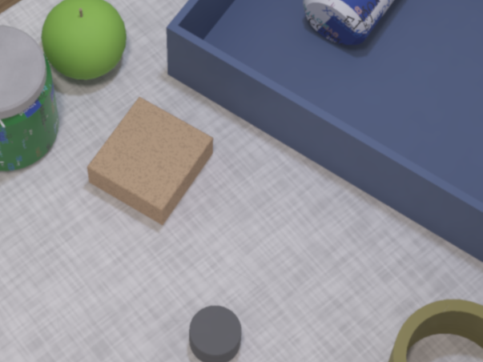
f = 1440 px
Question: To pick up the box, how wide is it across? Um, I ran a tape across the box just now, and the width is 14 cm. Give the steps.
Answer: Physical size ≈ 14.0 cm (from the question)
No estimate is needed, so the answer is 14.0 cm.
